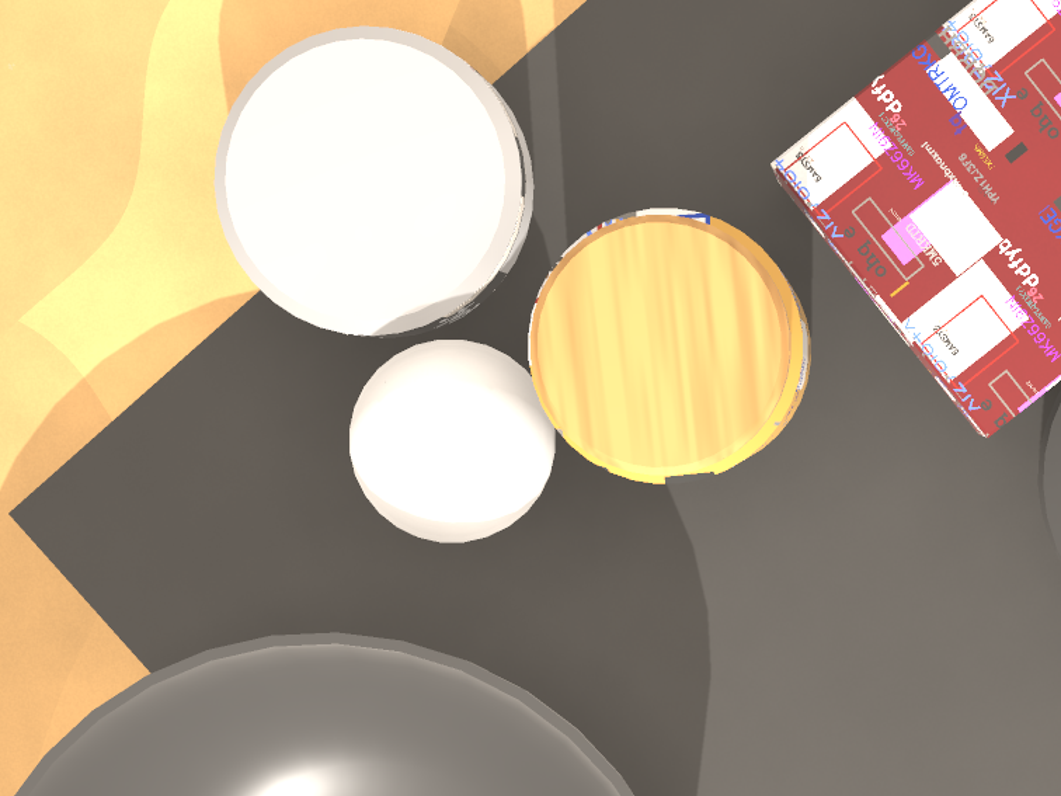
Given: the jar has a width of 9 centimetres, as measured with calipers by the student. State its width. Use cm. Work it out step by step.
Actual size ≈ 9.0 cm (given)
Answer: 9.0 cm
